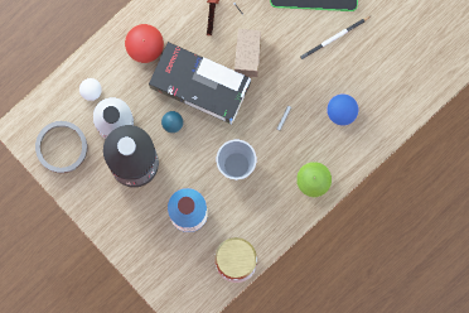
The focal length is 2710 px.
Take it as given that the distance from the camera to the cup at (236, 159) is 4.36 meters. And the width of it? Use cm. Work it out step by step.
Distance = 436.0 cm (from the question)
Edge pixels: (217, 159), (255, 159)
Apparent span = 255 - 217 = 38 px
Actual span = distance * apparent span / focal length = 436.0 * 38 / 2710 = 6.1 cm
